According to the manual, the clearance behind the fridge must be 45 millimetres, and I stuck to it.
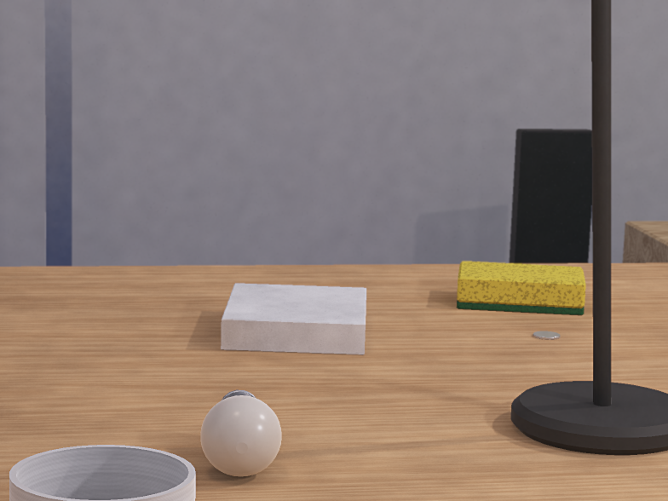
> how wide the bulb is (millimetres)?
46 mm
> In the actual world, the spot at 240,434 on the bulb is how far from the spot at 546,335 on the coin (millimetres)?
443 mm
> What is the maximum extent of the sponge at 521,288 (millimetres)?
106 mm
